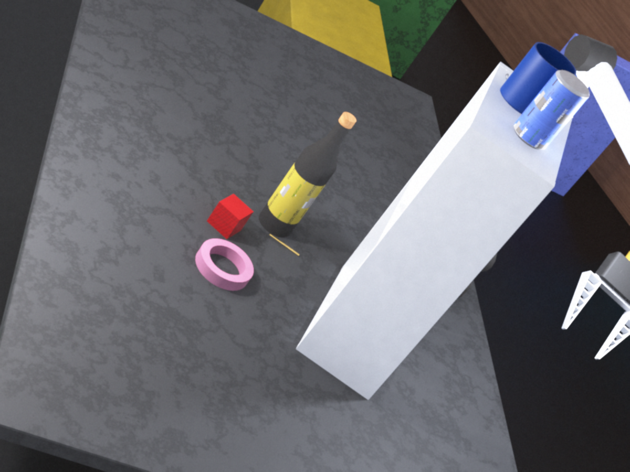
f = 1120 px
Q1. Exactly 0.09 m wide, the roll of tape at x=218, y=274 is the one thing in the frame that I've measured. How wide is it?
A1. 0.09 m.

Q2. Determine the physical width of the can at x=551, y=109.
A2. 0.05 m.

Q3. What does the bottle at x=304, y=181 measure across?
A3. 0.06 m.

